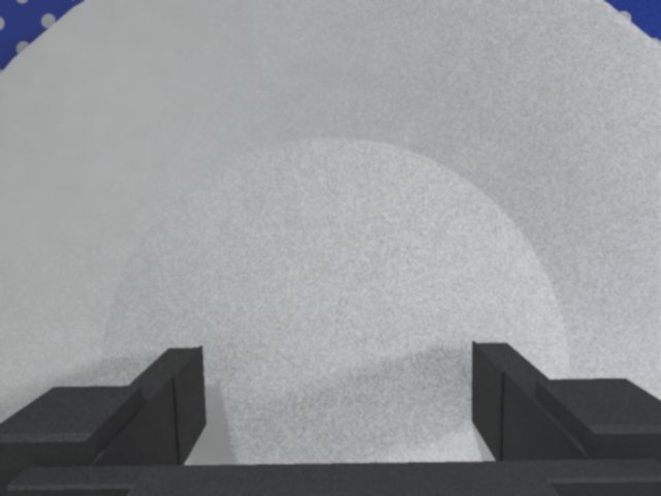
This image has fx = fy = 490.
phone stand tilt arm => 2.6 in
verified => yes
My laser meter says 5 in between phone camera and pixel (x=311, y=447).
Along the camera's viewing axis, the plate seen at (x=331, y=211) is 5 in out.
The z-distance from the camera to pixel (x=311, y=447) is 5 in.
